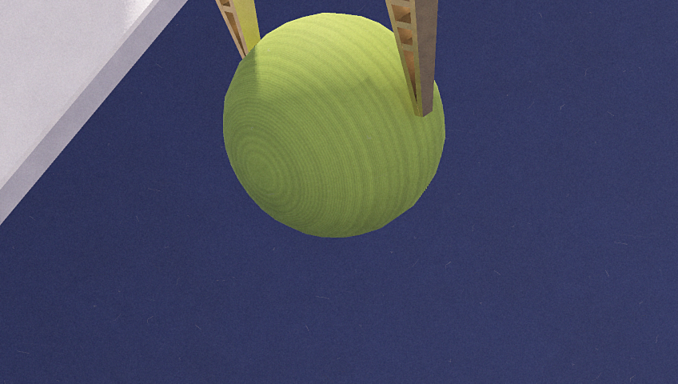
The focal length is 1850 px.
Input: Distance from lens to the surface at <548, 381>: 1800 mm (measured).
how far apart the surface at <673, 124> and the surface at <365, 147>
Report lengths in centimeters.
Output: 121 centimeters
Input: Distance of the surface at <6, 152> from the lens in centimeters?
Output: 106.7 centimeters
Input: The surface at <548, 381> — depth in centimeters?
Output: 180 centimeters
